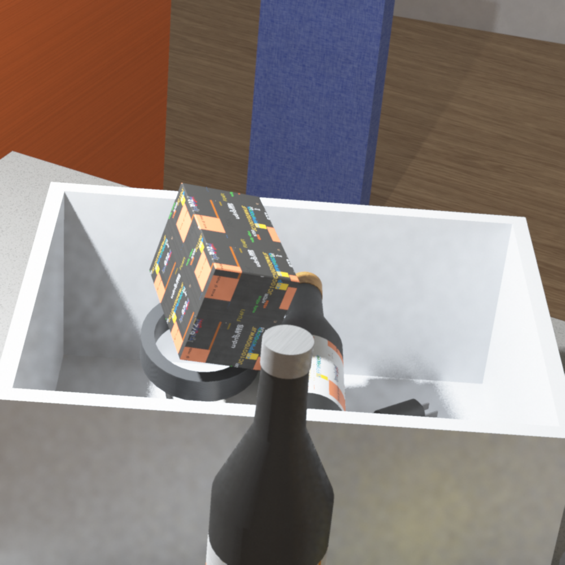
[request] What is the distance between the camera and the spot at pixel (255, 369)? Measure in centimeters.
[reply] Maybe 120.6 centimeters.
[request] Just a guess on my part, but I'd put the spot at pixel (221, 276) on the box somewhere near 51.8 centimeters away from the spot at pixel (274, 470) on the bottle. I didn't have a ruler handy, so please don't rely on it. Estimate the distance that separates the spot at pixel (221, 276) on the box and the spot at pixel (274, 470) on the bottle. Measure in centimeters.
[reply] I get 23.5 centimeters.
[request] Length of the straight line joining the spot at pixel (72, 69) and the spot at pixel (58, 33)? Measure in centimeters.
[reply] It comes to 7.9 centimeters.
